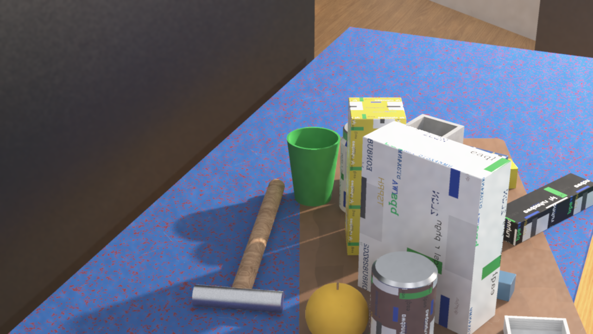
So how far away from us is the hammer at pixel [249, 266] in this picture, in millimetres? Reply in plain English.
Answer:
The distance from the camera to the hammer at pixel [249, 266] is 1268 millimeters.
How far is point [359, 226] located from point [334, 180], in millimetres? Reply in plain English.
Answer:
Going straight from point [359, 226] to point [334, 180] covers 226 millimeters.
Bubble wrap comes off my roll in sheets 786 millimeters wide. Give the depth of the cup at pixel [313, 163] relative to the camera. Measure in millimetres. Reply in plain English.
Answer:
The camera is separated from the cup at pixel [313, 163] by 1422 millimeters.
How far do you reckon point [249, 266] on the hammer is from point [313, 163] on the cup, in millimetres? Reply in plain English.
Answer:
A string stretched from point [249, 266] on the hammer to point [313, 163] on the cup would measure 220 millimeters.
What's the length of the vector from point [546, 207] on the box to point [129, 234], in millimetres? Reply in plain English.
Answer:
Between point [546, 207] on the box and point [129, 234], the distance is 584 millimeters.
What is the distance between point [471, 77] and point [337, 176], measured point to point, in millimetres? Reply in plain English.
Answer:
Going straight from point [471, 77] to point [337, 176] covers 504 millimeters.
